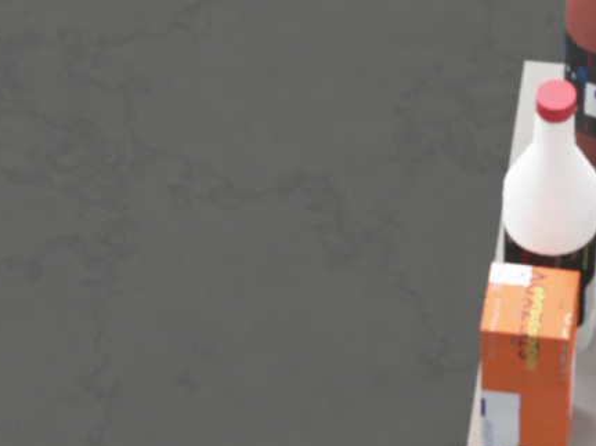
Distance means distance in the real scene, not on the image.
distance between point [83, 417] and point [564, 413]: 1.05 m
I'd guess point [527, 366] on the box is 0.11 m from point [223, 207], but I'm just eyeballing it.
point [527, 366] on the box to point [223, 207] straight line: 1.2 m
